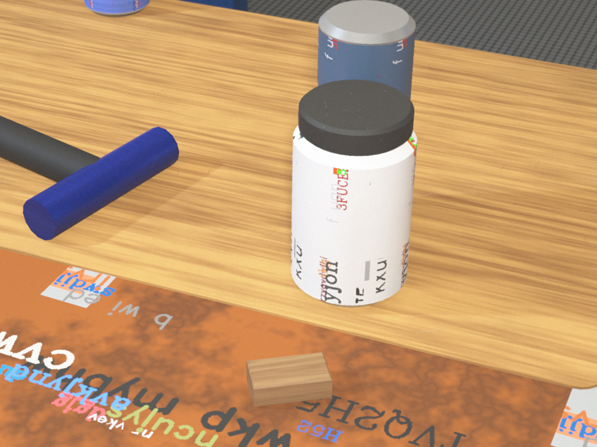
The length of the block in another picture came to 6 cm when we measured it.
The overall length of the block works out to 4.1 cm.
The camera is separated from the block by 61.6 cm.
